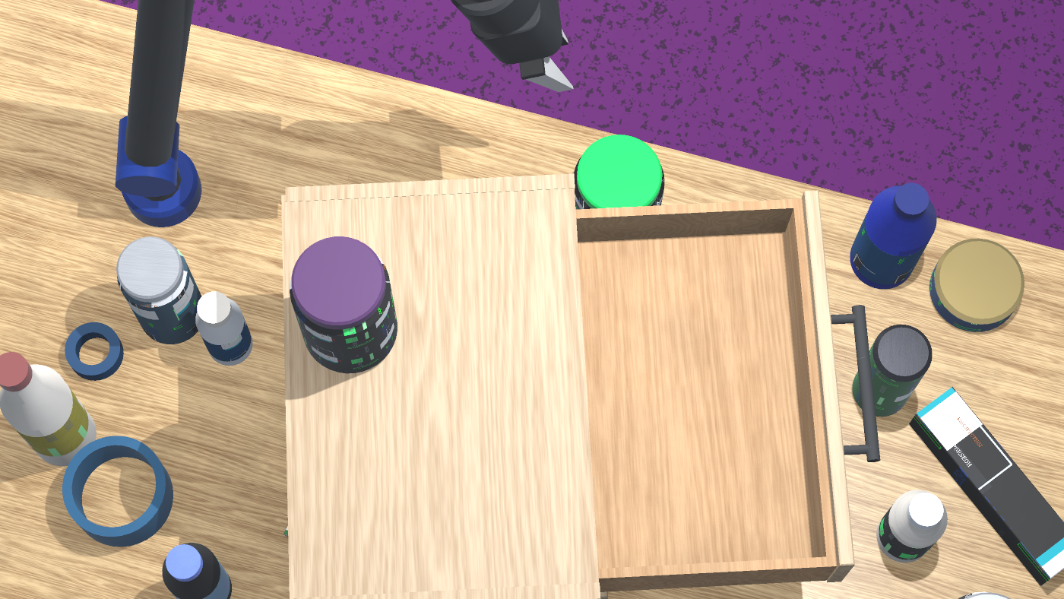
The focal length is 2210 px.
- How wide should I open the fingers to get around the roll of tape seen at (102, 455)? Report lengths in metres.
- 0.1 m.
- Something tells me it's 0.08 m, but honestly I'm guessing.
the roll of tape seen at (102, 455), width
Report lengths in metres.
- 0.1 m.
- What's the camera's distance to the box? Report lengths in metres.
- 2.02 m.
